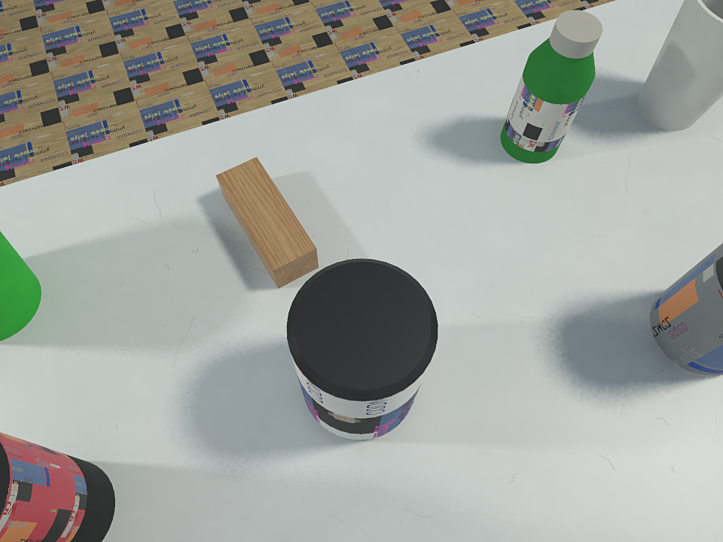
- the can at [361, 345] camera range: 10.4 inches.
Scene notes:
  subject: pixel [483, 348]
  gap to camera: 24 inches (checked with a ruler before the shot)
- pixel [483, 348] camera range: 24 inches.
